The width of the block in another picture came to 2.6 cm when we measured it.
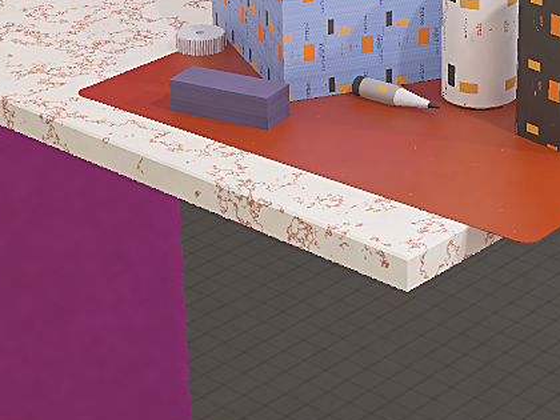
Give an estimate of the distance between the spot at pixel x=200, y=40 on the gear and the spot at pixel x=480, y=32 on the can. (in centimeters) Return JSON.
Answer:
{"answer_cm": 30}
